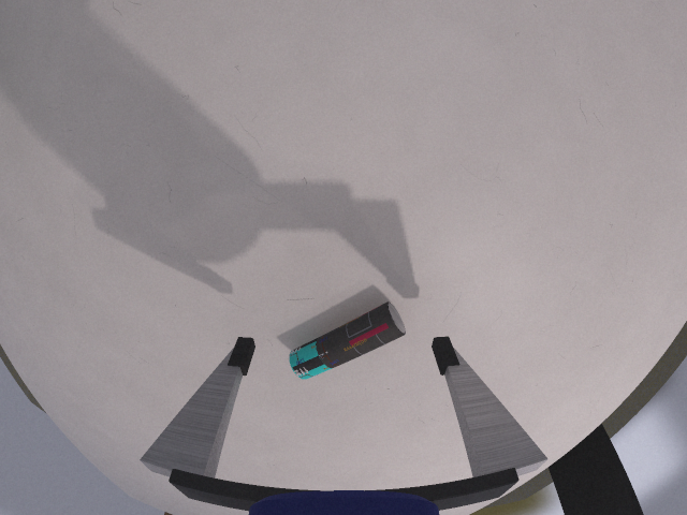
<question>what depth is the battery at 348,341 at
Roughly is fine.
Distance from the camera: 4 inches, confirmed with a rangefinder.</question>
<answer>4 inches</answer>
